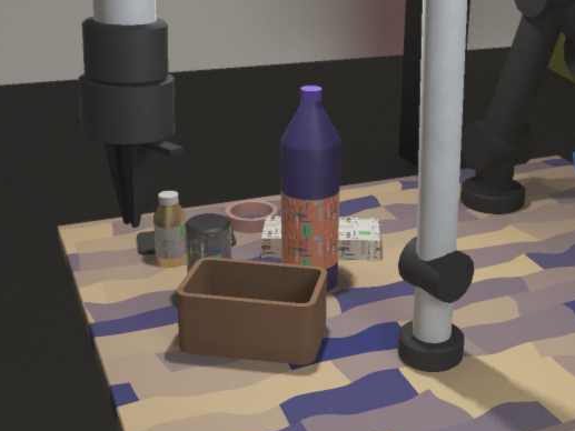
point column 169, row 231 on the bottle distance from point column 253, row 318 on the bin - 30.5 cm.
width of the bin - 19.5 cm.
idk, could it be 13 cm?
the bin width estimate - 19.5 cm.
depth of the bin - 110.9 cm.
